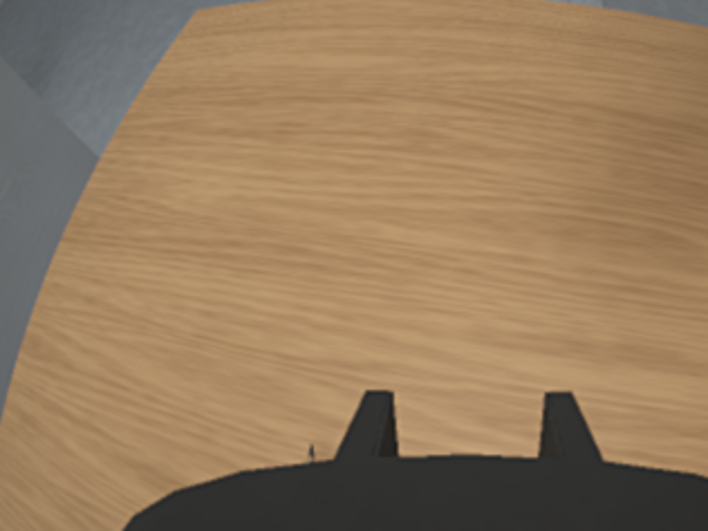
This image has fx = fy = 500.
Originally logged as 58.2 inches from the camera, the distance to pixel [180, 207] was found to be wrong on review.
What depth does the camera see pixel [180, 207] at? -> about 8.7 inches
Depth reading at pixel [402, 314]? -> about 6.6 inches
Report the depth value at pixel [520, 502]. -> about 0.8 inches
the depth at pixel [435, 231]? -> about 7 inches
